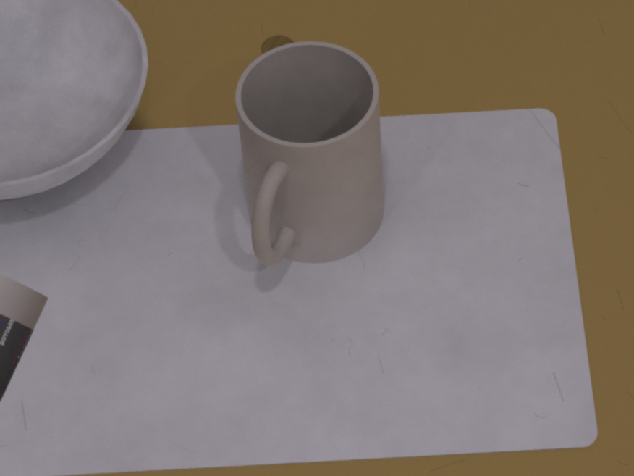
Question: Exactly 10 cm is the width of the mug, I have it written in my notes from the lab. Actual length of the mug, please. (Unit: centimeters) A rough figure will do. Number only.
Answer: 17

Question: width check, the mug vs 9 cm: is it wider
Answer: yes

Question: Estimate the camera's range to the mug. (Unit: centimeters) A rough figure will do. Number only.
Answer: 147

